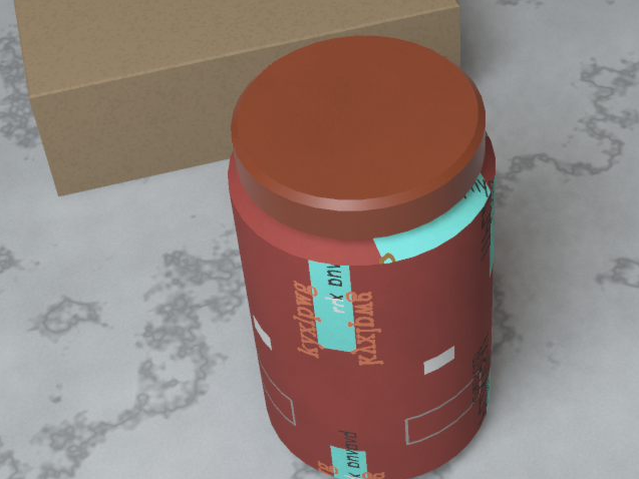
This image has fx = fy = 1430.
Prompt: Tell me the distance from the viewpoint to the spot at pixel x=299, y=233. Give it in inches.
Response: 15 inches

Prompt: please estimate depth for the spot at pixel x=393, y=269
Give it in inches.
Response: 15 inches

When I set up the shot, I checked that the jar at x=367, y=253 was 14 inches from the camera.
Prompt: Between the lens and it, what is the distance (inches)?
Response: 14 inches

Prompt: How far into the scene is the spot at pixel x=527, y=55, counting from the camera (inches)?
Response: 22.2 inches

